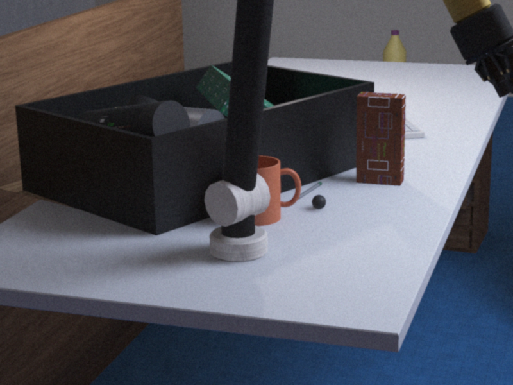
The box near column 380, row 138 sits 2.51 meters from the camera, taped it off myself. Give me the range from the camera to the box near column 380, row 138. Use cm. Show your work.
Distance from the camera ≈ 251.0 cm (your figure)
Answer: 251.0 cm
